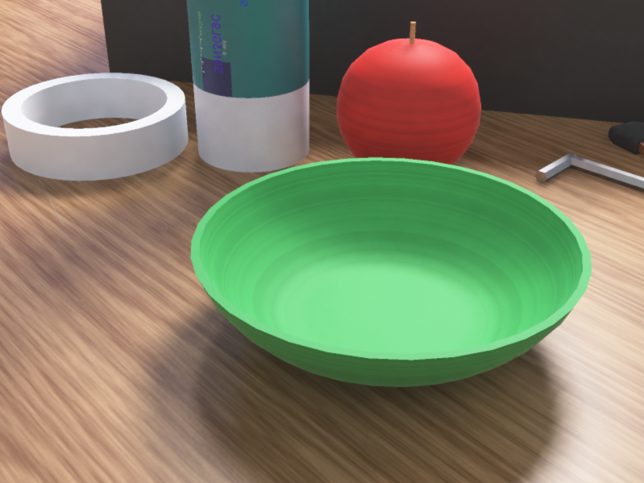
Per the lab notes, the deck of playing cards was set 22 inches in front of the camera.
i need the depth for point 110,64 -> 22.3 inches.
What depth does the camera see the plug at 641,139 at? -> 18 inches.
